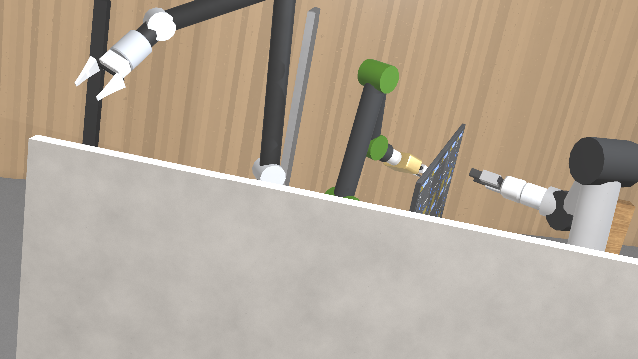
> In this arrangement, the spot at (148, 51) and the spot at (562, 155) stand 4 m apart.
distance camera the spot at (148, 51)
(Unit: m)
1.83 m.
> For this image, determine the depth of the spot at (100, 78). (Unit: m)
3.56 m.
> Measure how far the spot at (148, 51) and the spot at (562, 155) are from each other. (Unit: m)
4 m.
